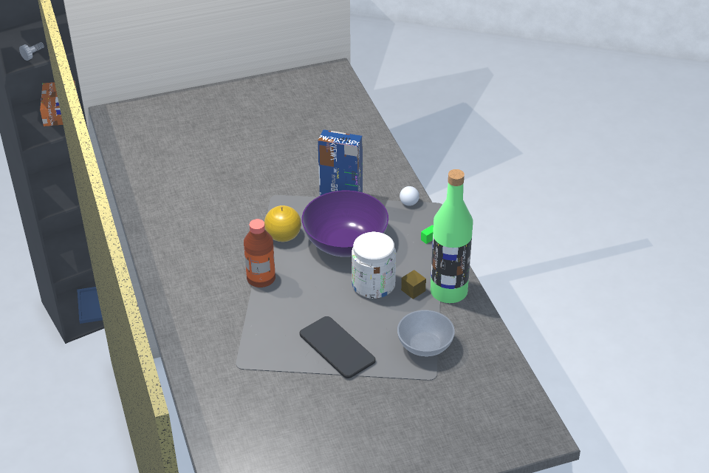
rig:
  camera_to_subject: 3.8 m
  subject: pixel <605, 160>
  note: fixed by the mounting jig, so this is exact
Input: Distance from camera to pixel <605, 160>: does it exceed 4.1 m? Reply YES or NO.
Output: NO
